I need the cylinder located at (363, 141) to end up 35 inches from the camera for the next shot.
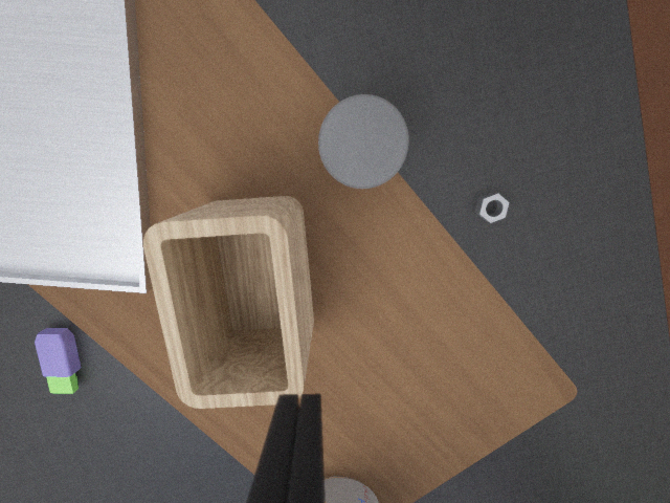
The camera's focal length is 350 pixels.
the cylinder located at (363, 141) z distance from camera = 7 inches
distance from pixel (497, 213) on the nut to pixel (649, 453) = 9 inches
